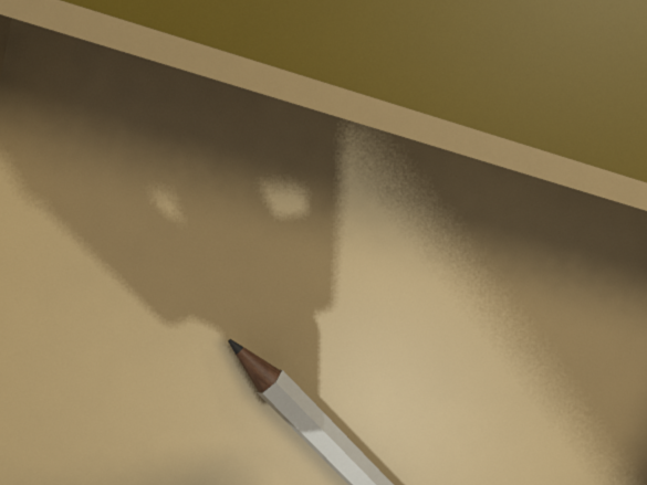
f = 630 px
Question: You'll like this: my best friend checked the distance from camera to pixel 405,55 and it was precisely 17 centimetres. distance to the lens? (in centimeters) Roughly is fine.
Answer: 17

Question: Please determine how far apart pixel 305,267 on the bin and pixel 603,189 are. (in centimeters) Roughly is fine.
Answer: 8

